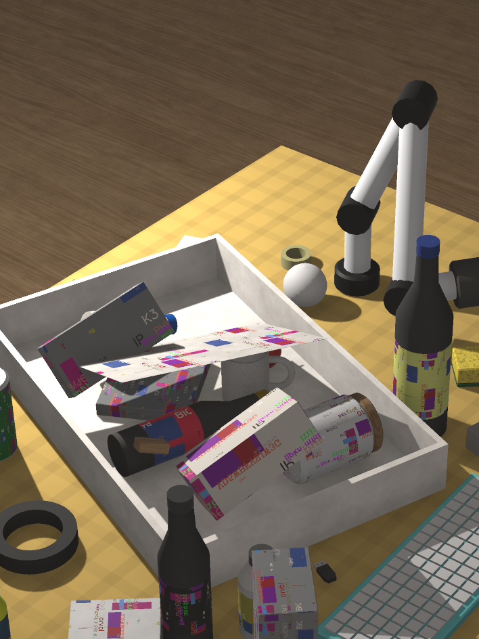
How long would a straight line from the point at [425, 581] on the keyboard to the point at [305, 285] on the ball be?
about 0.61 meters
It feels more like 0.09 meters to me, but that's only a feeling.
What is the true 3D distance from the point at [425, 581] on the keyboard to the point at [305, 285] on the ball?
about 0.61 meters
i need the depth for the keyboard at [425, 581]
about 2.07 meters
